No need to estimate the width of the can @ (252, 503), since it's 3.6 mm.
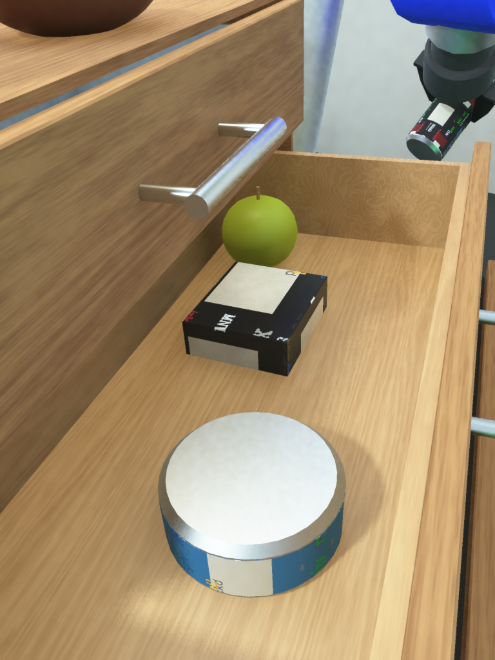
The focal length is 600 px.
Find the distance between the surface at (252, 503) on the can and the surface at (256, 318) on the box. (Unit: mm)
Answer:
It comes to 154 mm.
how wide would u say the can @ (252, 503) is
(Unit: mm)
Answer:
3.6 mm can't be right. It looks like about 81 mm.
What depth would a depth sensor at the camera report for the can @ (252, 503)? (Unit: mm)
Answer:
255 mm from the camera.
